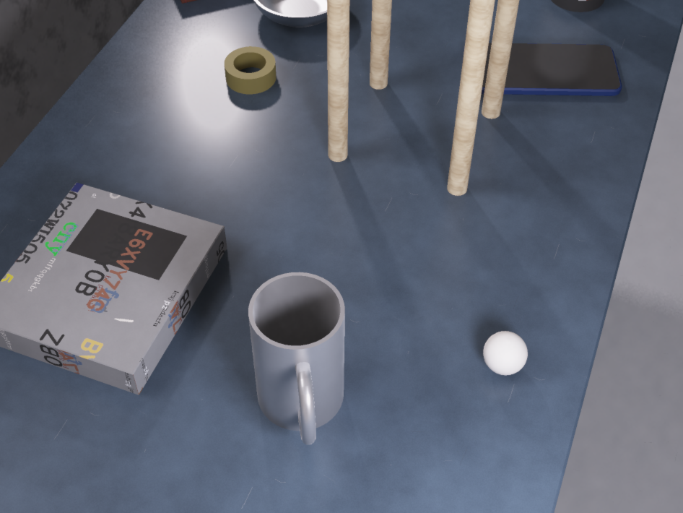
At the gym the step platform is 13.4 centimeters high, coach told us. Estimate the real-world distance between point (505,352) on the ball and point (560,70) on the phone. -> 36.7 centimeters.
